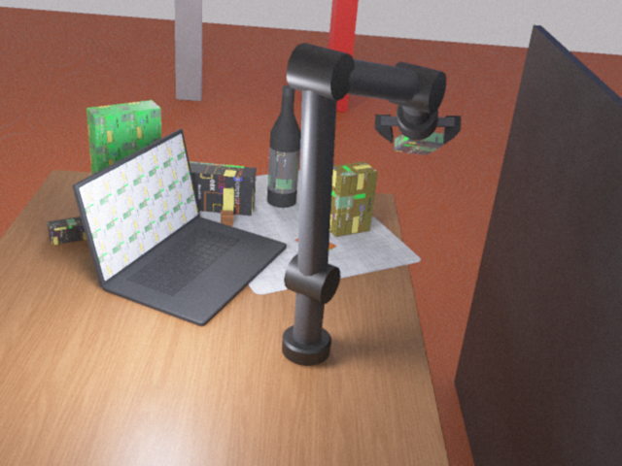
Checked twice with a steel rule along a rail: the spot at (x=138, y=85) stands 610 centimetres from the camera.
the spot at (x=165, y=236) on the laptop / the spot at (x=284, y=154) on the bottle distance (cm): 48
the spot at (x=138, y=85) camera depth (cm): 610
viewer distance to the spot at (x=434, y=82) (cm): 155.7
